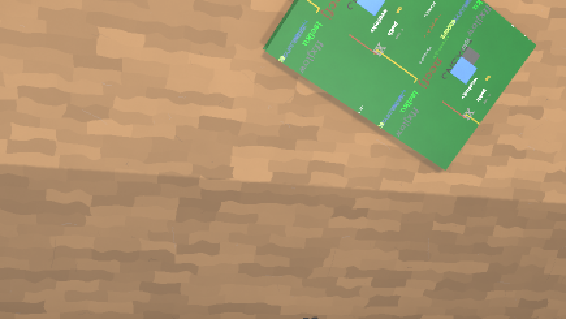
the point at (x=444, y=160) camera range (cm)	42.4
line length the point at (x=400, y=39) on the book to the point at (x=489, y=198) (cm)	16.5
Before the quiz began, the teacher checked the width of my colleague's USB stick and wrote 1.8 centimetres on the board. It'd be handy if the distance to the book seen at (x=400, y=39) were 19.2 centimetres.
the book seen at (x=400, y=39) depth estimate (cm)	38.6
